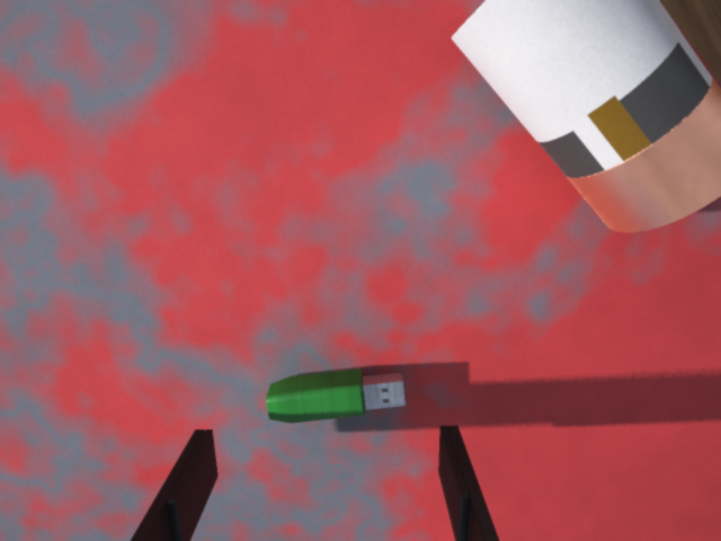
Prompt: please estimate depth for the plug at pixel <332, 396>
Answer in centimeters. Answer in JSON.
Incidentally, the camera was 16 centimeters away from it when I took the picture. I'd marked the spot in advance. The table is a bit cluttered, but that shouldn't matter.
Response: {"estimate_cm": 16}

